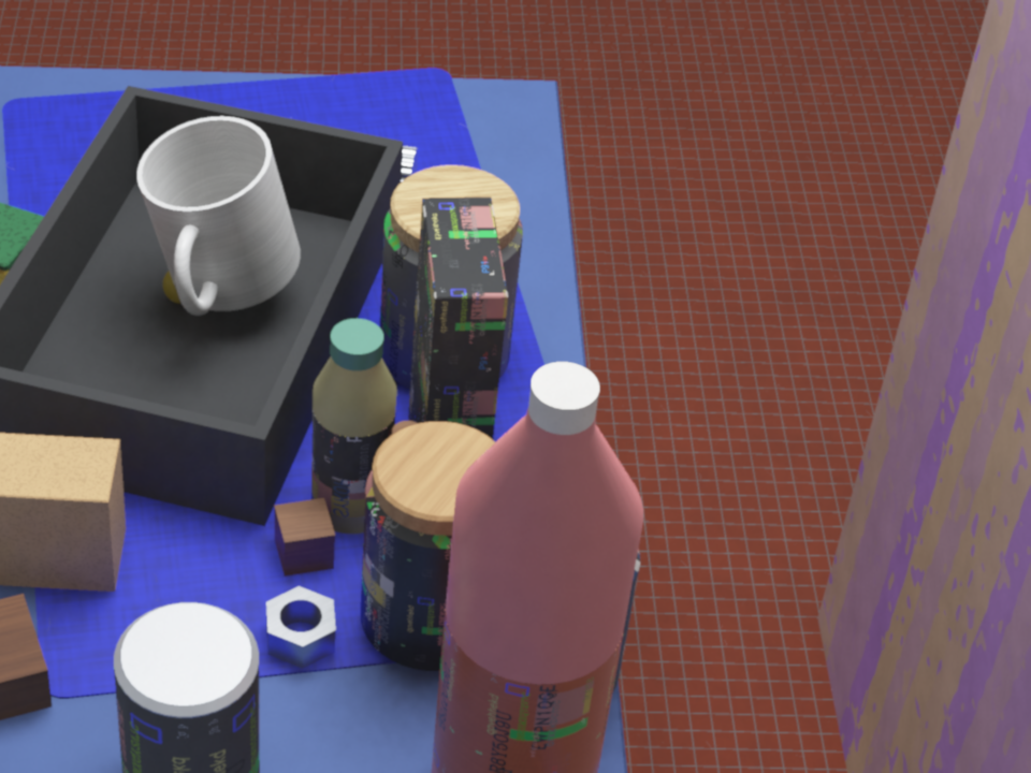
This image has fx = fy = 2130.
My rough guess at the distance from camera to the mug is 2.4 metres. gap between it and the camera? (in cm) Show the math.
Physical span ≈ 12.5 cm
Endpoints: (190, 121), (251, 305)
Span in pixels = √((251 - 190)² + (305 - 121)²) = 194 px
Depth = focal length · physical span / span in pixels = 2130 · 12.5 / 194 = 137.2 cm
